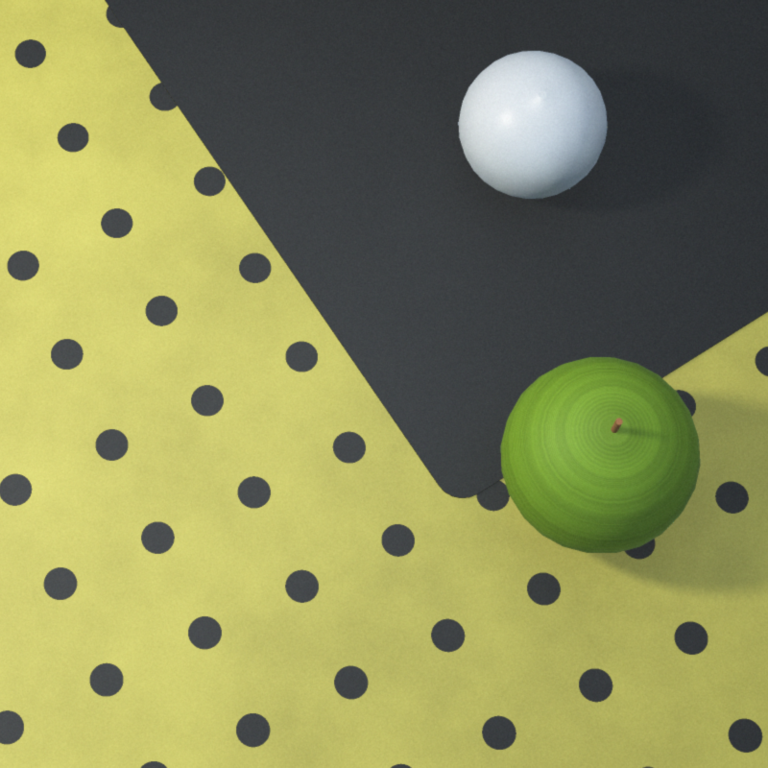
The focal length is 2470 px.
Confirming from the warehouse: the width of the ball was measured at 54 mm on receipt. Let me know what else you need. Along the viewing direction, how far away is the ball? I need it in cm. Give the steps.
Real span ≈ 5.4 cm (given)
Endpoints: (459, 124), (607, 124)
Apparent span = 607 − 459 = 148 px
Depth = focal length × real span / apparent span = 2470 × 5.4 / 148 = 90.1 cm
